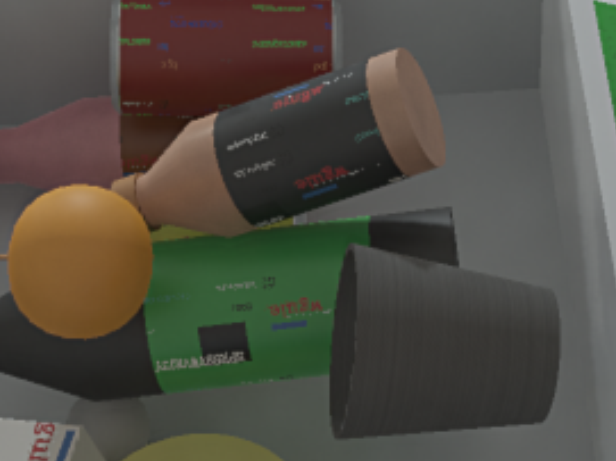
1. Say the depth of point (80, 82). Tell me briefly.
109.7 cm, roughly.
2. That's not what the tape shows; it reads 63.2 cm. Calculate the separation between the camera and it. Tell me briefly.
No need to estimate: it's 63.2 cm.
